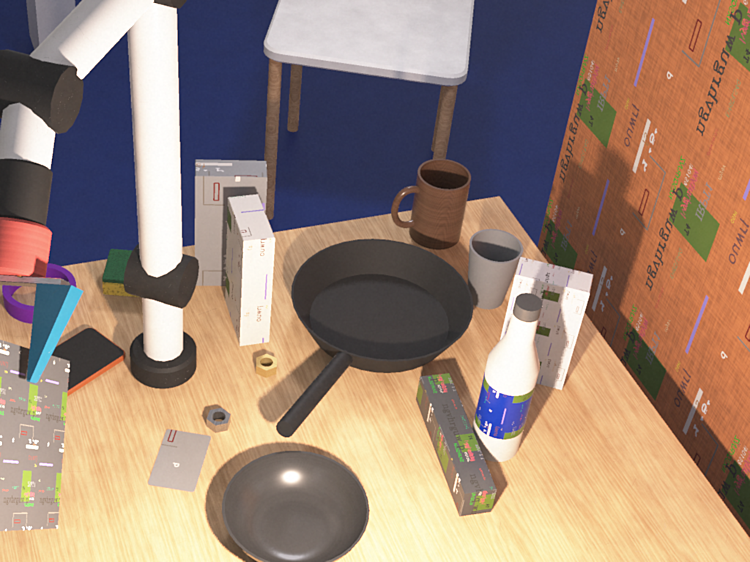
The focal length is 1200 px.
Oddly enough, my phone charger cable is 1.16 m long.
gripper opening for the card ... 0.05 m
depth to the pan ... 1.61 m
